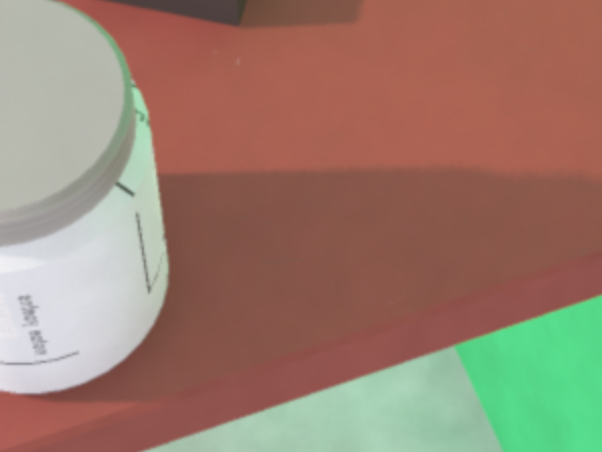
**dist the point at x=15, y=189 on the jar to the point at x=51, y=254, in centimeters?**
around 2.1 cm

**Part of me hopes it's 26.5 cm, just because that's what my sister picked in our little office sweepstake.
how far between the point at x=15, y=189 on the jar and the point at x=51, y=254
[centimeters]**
around 2.1 cm

